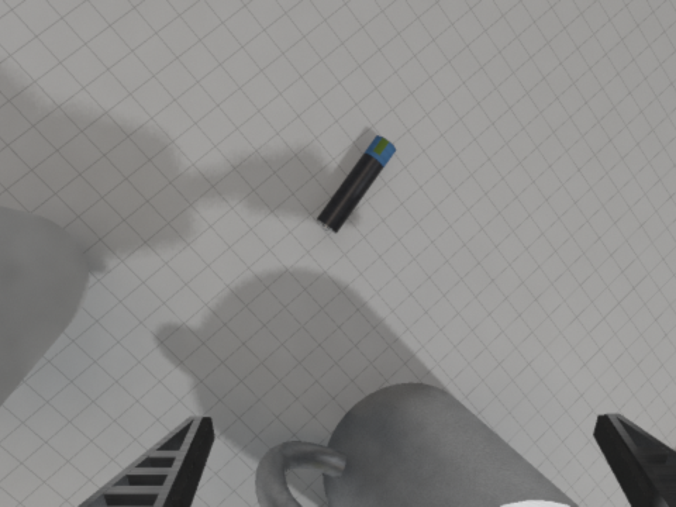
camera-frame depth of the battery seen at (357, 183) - 0.206m
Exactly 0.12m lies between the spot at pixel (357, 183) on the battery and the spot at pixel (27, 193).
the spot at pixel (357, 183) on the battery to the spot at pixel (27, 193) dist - 0.12m
